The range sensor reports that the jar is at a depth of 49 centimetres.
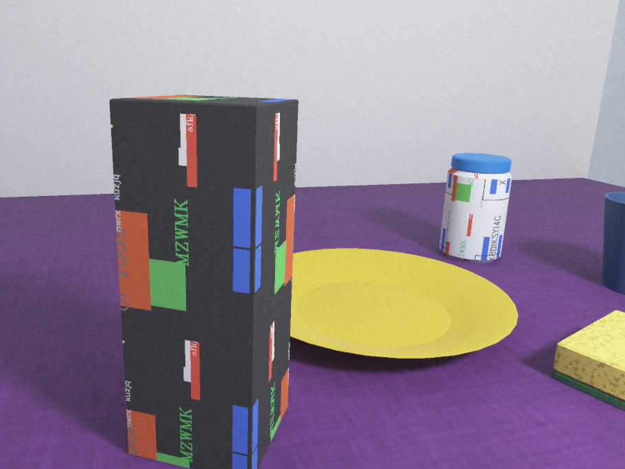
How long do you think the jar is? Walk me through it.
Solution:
Distance ≈ 49.0 cm (from the question)
Edge pixels: (470, 262), (482, 154)
Span in pixels = sqrt((482 - 470)^2 + (262 - 154)^2) = 109 px
Focal length ≈ 530 px
Actual span = distance * span in pixels / focal length = 49.0 * 109 / 530 = 10.1 cm
